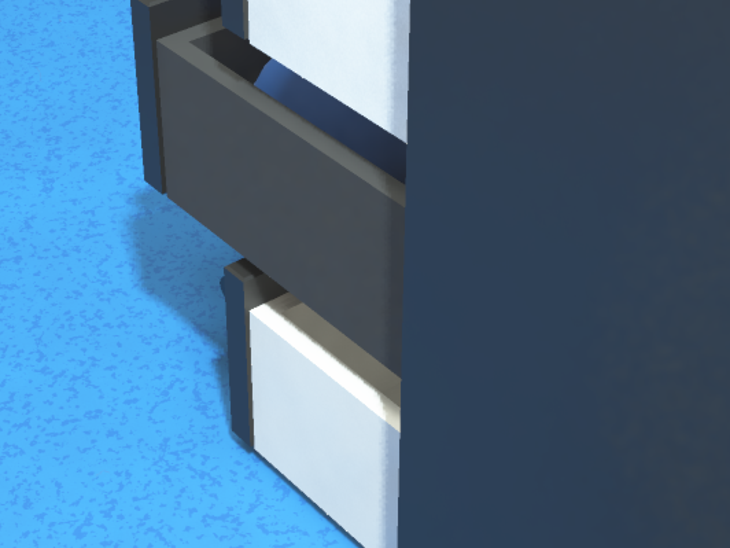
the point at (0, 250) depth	29.9 inches
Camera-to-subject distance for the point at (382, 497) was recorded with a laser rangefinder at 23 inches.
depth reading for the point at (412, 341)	20 inches
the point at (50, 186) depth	31.6 inches
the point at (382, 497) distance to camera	23 inches
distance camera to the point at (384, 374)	26.2 inches
